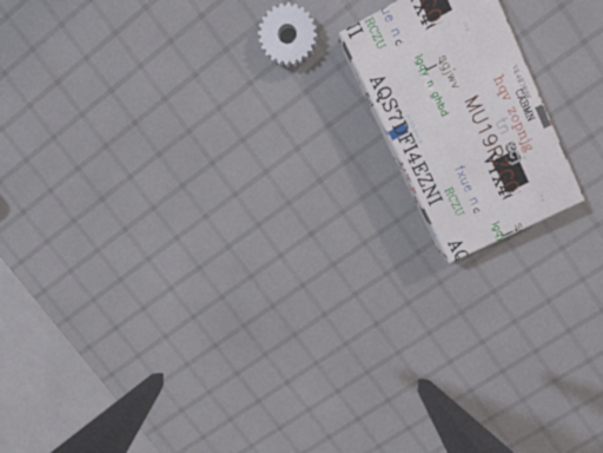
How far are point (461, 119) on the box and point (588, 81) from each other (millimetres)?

Straight line: 68 mm.

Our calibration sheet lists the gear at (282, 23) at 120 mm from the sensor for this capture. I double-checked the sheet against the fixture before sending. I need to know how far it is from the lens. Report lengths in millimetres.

The camera is 120 mm from the gear at (282, 23).

